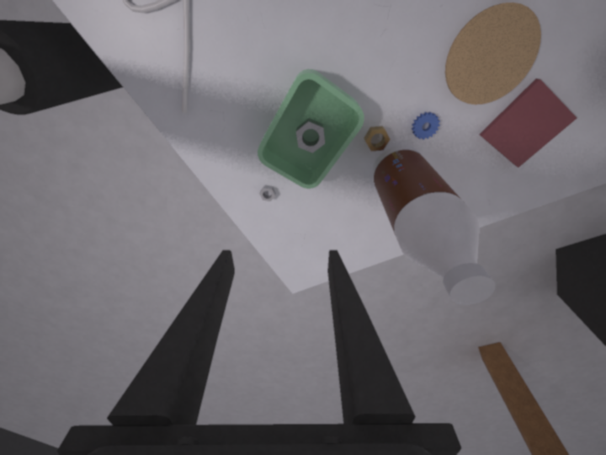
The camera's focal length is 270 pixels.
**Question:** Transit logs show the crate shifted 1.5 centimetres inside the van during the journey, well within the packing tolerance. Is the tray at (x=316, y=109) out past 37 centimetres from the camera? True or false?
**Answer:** false

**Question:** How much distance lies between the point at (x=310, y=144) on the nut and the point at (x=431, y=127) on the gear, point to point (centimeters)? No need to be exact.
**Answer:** 14 centimetres

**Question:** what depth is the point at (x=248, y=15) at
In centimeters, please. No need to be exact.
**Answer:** 27 centimetres

